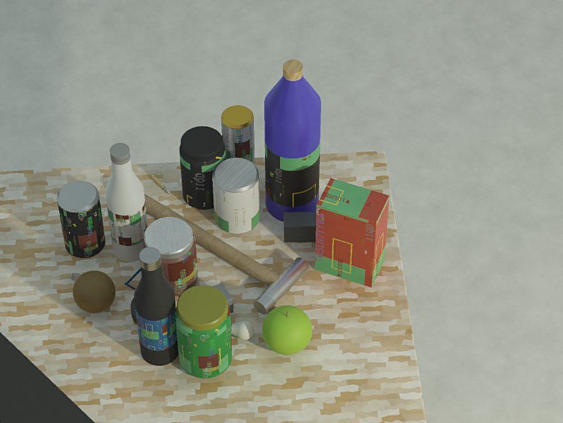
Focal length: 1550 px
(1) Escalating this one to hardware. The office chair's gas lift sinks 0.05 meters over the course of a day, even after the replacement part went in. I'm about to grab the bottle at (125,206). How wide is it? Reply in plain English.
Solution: I'd put it at 0.06 meters.
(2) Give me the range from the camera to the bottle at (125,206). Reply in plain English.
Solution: I'd say 2.39 meters.
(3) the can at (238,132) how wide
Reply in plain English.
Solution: 0.05 meters wide.
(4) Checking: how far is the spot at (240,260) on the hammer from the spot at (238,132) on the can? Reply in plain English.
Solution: I'd say 0.21 meters.
